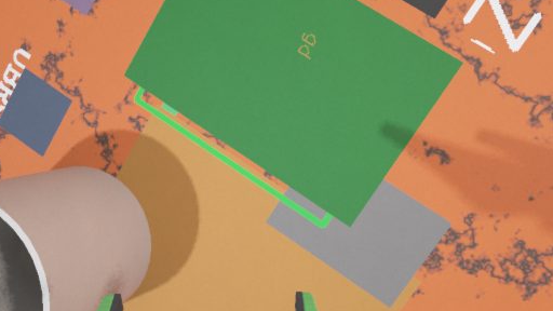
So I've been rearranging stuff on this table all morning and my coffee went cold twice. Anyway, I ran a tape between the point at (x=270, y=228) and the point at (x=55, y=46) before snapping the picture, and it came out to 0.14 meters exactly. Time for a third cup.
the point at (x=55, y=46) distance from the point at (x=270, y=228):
0.14 meters
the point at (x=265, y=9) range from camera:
0.22 meters
